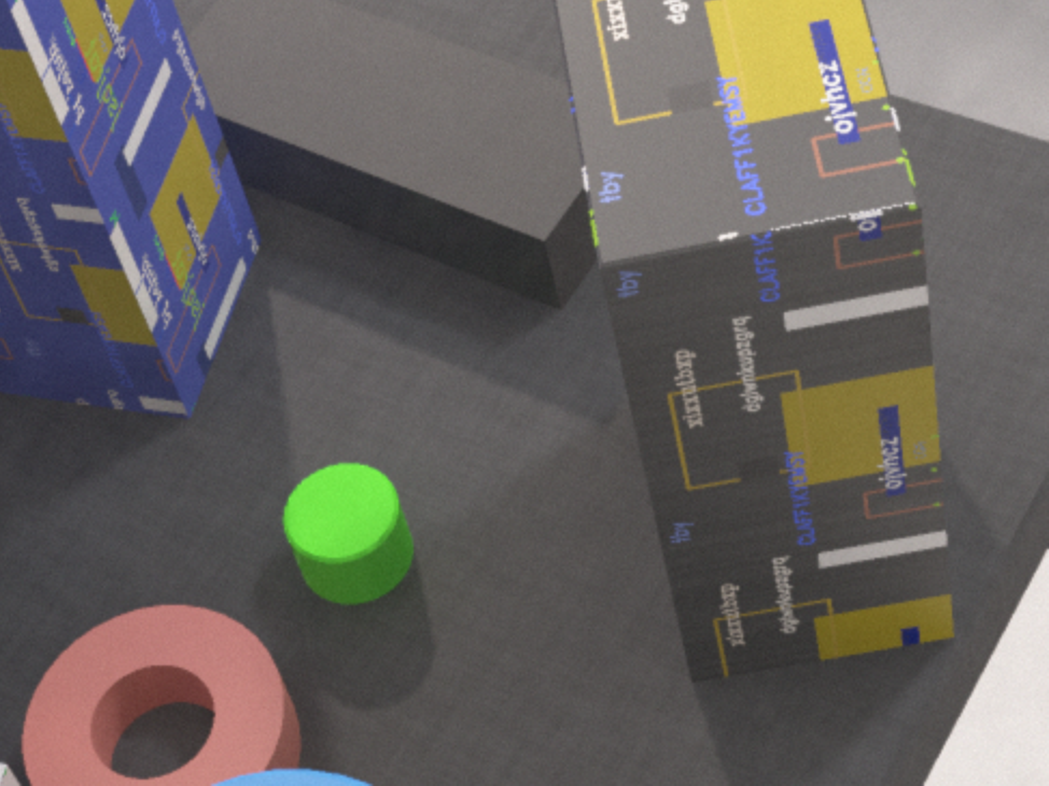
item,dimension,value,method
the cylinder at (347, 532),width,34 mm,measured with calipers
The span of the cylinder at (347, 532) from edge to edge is 34 mm.
